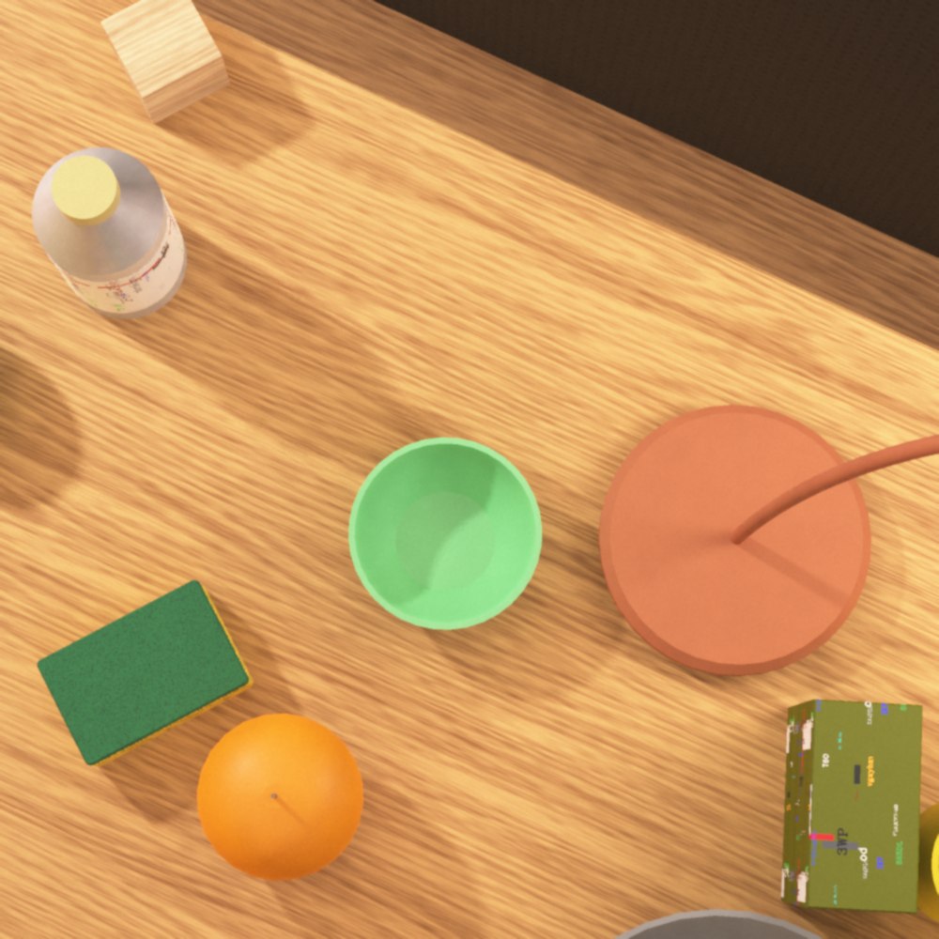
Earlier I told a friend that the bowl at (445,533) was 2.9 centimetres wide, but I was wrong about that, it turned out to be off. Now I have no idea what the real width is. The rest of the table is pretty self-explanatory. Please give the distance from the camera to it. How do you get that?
Actual size ≈ 9.5 cm
Opposite edges: (348, 533), (541, 533)
Apparent size = 541 - 348 = 193 px
Focal length ≈ 2320 px
Distance = focal length * actual size / apparent size = 2320 * 9.5 / 193 = 114.2 cm
